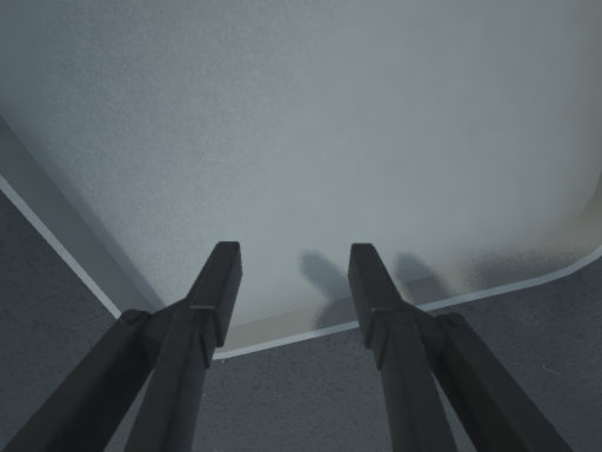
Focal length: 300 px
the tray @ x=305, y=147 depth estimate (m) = 0.139
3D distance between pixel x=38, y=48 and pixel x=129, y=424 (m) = 0.286
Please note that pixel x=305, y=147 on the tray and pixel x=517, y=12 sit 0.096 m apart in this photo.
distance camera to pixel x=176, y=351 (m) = 0.07
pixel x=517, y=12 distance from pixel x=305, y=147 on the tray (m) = 0.096
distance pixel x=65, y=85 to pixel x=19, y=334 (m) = 0.183
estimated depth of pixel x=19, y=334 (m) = 0.205
